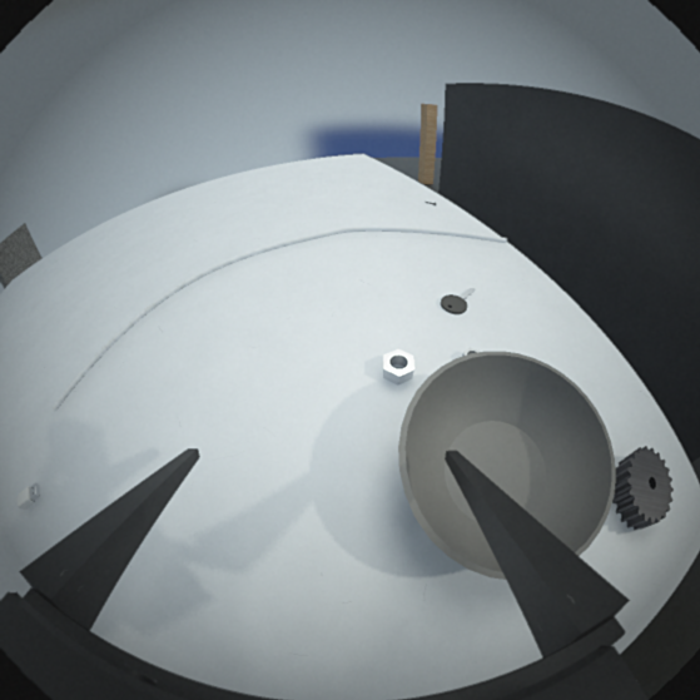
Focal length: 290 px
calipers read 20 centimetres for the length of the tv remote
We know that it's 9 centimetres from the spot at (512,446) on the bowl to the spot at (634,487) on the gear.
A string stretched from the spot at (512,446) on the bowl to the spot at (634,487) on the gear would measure 9 centimetres.
